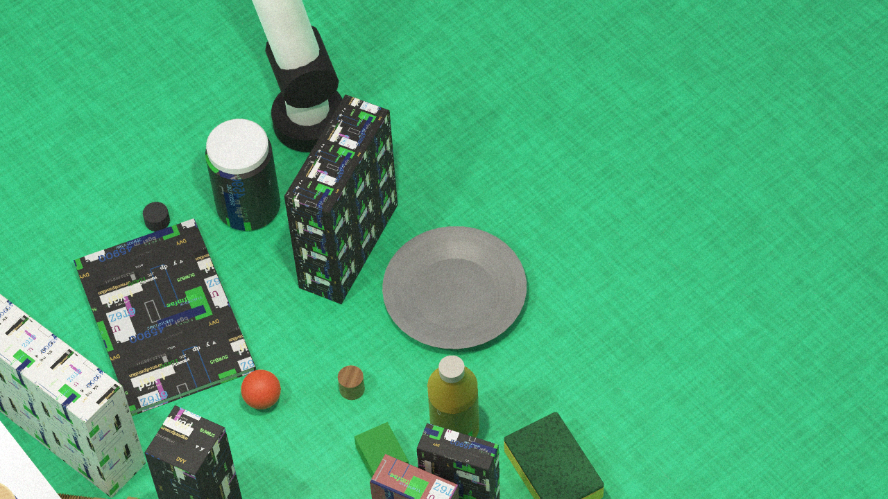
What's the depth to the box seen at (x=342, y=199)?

The depth of the box seen at (x=342, y=199) is 2.69 m.

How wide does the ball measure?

The width across the ball works out to 0.05 m.

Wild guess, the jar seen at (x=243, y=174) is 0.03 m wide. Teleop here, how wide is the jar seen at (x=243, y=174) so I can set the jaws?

The true width of the jar seen at (x=243, y=174) is 0.08 m.

